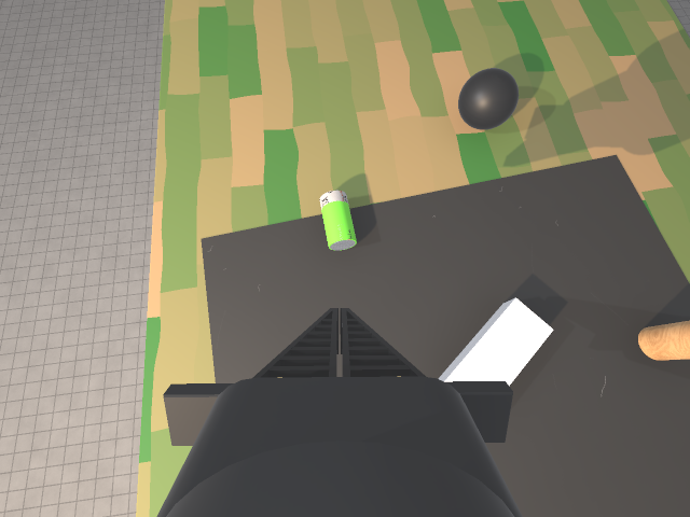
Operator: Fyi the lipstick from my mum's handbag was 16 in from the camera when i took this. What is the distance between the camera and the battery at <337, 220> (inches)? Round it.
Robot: 12 in
